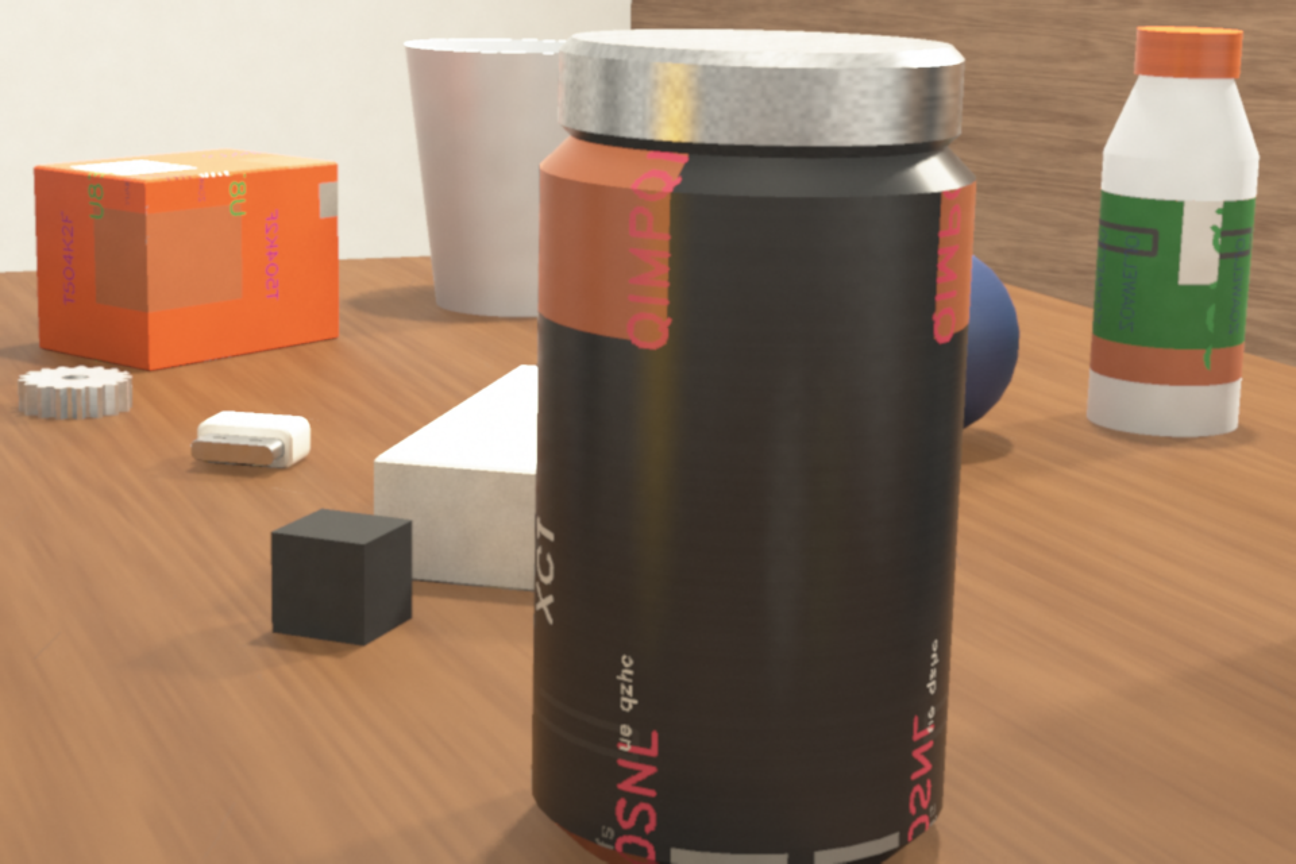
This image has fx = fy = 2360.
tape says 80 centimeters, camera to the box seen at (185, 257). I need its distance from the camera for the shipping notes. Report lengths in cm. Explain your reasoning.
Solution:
Depth ≈ 80.0 cm (as stated)
No estimate is needed, so the answer is 80.0 cm.
